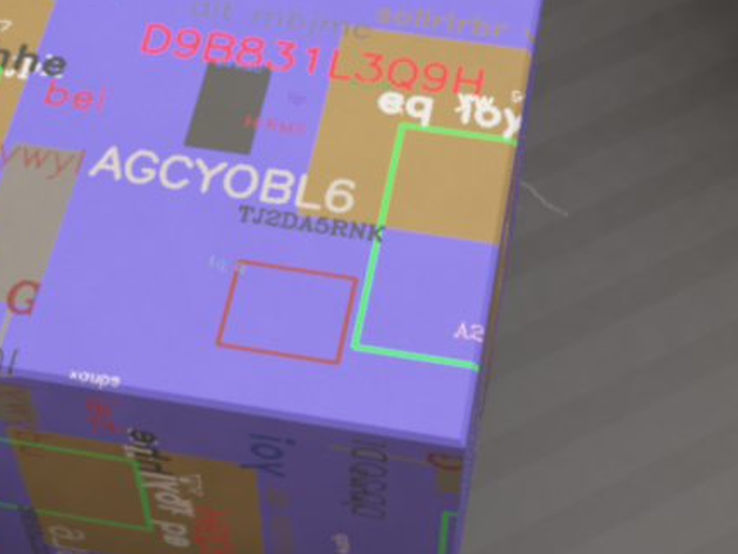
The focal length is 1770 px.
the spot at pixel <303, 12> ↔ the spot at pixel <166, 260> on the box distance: 4.8 cm
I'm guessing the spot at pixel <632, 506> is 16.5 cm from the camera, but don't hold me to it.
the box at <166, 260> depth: 23.9 cm
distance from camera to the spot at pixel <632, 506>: 30.2 cm
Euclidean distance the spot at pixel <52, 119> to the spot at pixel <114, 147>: 1.1 cm
